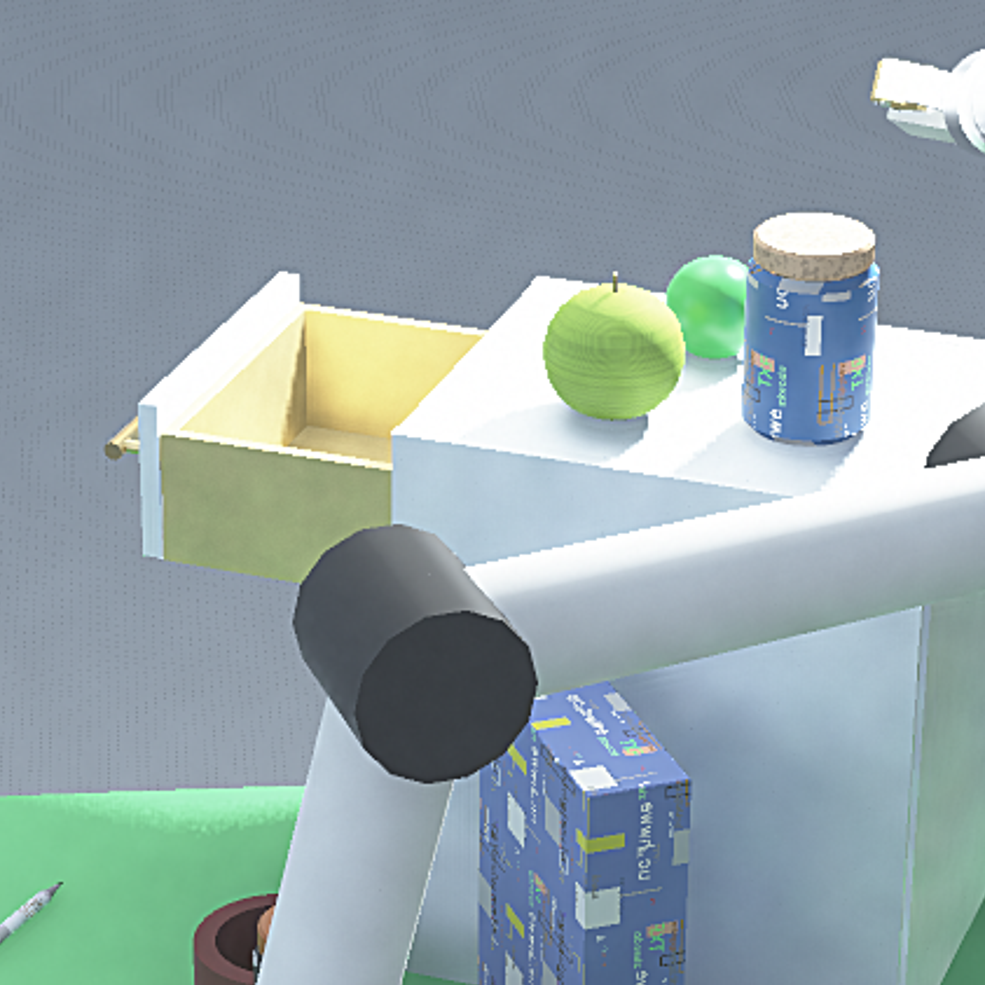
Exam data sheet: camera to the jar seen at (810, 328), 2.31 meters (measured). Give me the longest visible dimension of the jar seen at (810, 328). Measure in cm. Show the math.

Distance from the camera: about 231.0 cm (given)
Opposite edges: (804, 446), (815, 214)
Span in the image = sqrt((815 - 804)^2 + (446 - 214)^2) = 232 px
Focal length: about 4080 px
True span = distance from the camera * span in the image / focal length = 231.0 * 232 / 4080 = 13.1 cm
